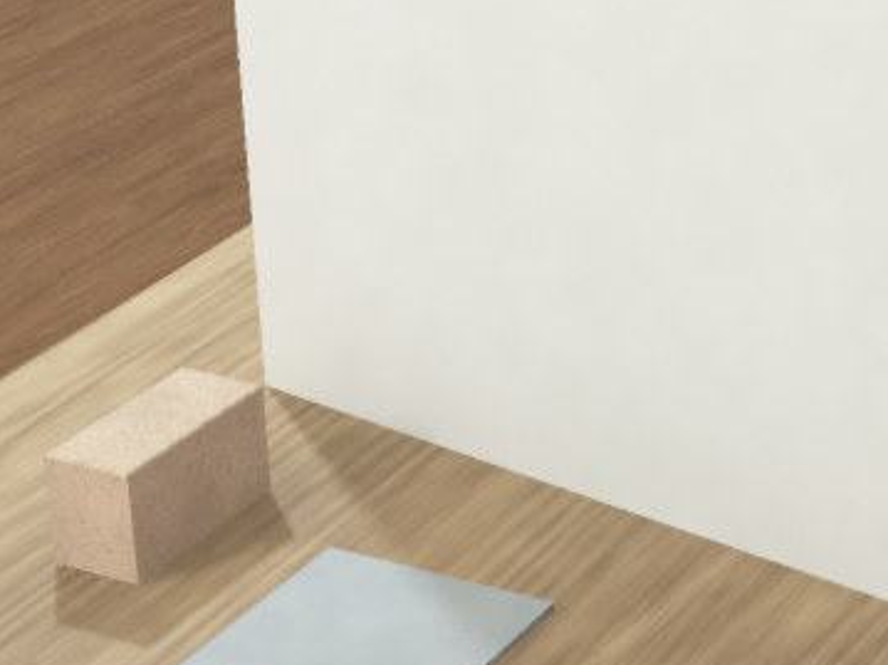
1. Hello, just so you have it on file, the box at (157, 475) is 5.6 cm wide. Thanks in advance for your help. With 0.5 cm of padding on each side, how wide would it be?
6.6 cm
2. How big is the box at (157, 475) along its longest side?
9 cm
